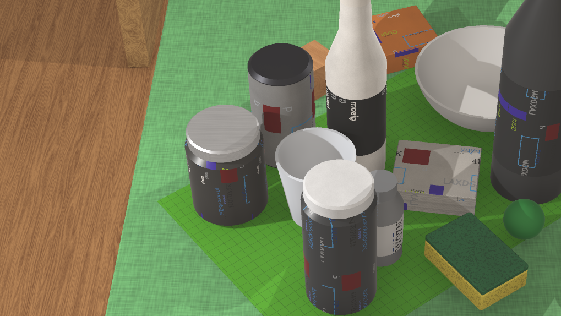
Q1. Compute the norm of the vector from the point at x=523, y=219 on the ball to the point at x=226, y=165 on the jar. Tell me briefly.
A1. Around 289 mm, point to point.

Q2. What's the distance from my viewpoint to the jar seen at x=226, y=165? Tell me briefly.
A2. About 1114 mm from the camera.

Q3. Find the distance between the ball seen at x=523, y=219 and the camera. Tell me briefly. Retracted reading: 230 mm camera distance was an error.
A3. That's 1115 mm.

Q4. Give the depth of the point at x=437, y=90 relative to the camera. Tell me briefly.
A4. The depth is 1287 mm.

